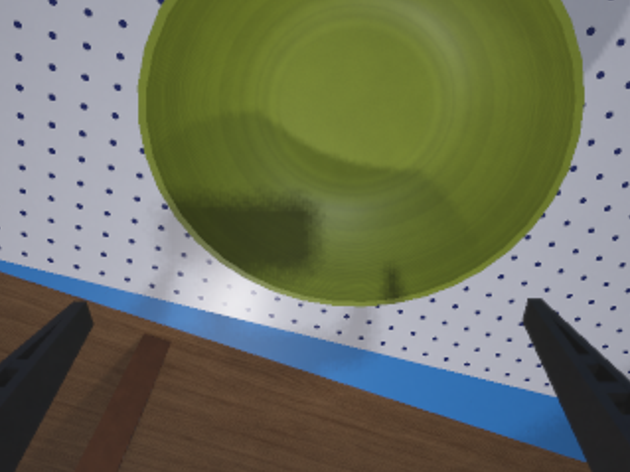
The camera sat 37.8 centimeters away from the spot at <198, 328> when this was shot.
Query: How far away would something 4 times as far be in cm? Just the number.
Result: 151.2
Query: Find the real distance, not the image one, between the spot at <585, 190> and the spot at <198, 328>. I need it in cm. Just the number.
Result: 30.5
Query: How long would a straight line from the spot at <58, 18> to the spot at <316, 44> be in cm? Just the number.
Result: 14.3
